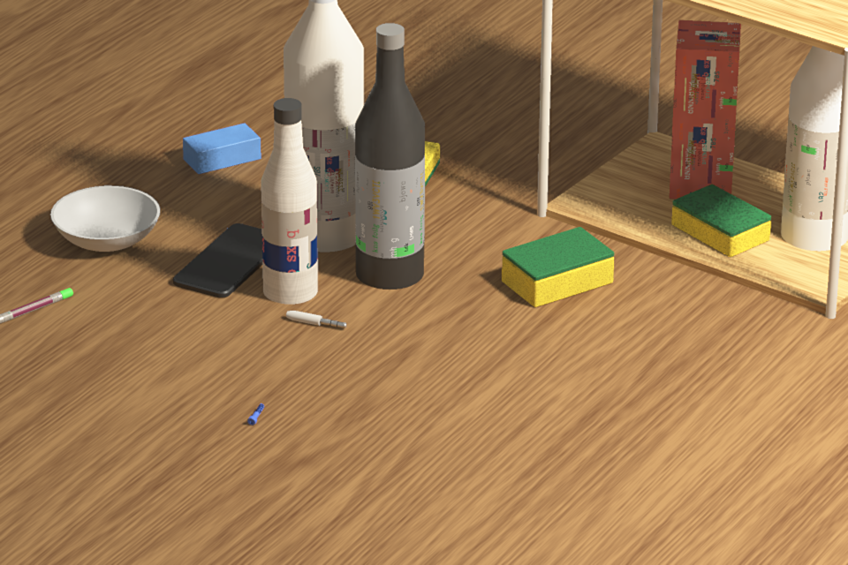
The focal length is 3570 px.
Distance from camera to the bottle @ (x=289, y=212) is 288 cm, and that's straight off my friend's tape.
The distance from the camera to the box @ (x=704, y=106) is 302 cm.
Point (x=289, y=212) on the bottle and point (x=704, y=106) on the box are 38 cm apart.
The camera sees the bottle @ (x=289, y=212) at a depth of 288 cm.
